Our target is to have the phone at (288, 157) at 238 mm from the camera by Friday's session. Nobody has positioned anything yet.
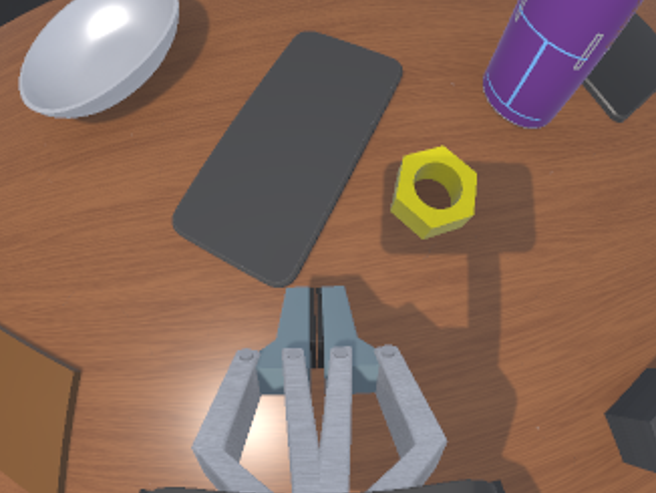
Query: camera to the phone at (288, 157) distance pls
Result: 192 mm.
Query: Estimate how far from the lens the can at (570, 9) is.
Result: 114 mm.
